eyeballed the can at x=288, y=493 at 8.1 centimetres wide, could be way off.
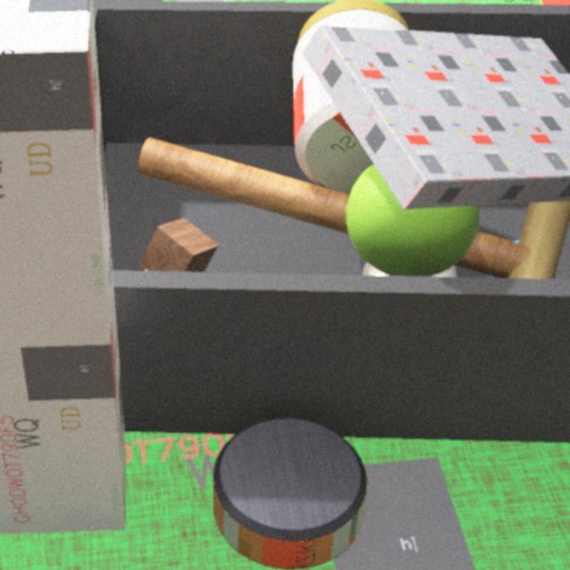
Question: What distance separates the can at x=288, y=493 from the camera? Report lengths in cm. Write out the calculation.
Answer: Physical size ≈ 8.3 cm
Edges: (213, 494), (366, 494)
Size in the image = 366 − 213 = 153 px
Focal length ≈ 1250 px
Distance from the camera = focal length × physical size ÷ size in the image = 1250 × 8.3 ÷ 153 = 67.8 cm
